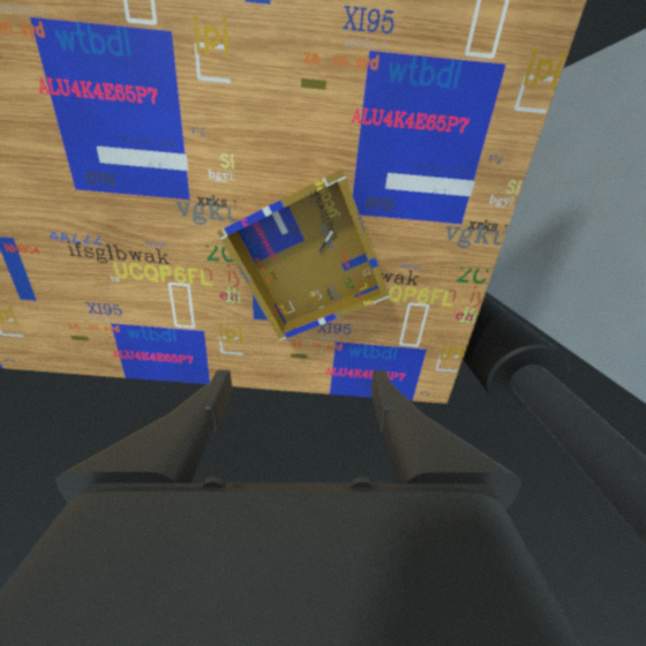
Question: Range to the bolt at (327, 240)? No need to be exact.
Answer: About 28 centimeters.

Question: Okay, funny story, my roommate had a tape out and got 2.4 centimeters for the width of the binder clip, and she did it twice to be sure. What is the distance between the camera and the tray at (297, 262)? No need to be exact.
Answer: About 30 centimeters.

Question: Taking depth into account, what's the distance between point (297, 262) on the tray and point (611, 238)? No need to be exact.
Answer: About 57 centimeters.

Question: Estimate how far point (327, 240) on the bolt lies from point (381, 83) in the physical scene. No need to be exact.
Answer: About 13 centimeters.

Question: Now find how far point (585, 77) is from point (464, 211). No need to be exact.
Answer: About 63 centimeters.

